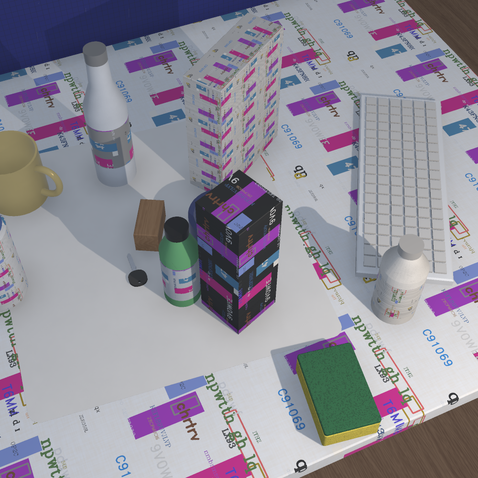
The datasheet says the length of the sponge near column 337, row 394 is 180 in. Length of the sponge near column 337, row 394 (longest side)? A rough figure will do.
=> Roughly 4 in. The 180 in figure must have the wrong number or unit.
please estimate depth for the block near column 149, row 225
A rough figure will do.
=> Approx. 41 in
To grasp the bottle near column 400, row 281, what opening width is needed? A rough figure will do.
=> Approx. 2 in
